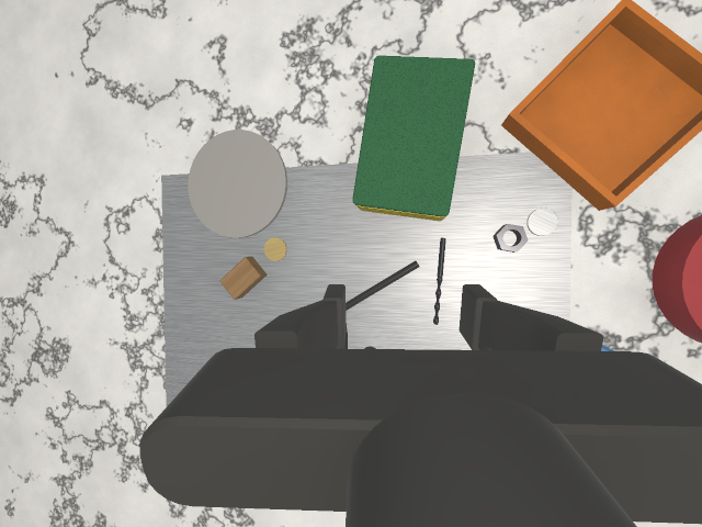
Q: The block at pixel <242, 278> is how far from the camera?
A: The camera sees the block at pixel <242, 278> at a depth of 0.256m.
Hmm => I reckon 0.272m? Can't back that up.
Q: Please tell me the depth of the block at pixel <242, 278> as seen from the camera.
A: The distance between the lens and the block at pixel <242, 278> is 0.256m.
